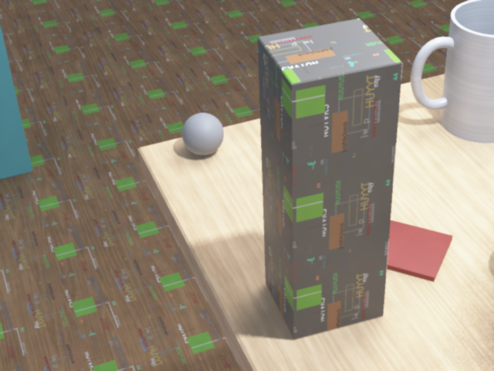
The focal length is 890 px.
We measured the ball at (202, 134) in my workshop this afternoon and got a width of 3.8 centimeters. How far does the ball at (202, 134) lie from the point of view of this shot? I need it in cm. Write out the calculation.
True size ≈ 3.8 cm (your figure)
Edges: (182, 134), (223, 134)
Size in the image = 223 - 182 = 41 px
Distance from the camera = focal length · true size / size in the image = 890 · 3.8 / 41 = 82.5 cm
